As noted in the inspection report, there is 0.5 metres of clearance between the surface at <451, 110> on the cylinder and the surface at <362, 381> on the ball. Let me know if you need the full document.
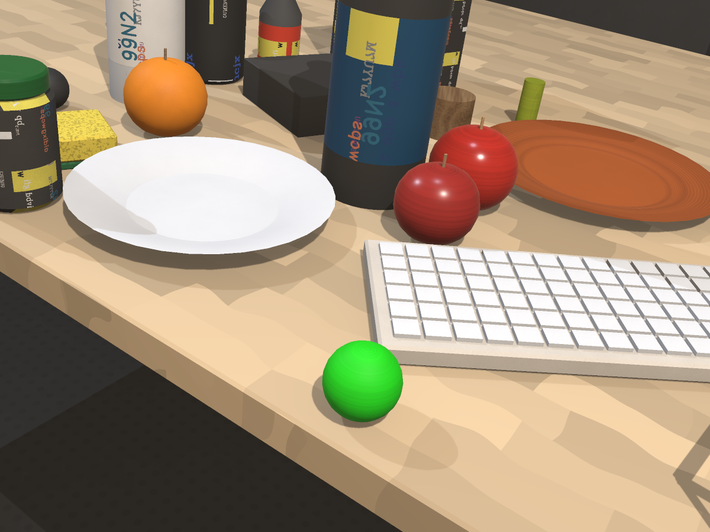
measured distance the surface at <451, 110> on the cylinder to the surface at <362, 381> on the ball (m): 0.5
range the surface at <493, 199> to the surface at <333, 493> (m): 1.162
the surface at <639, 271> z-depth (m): 0.614
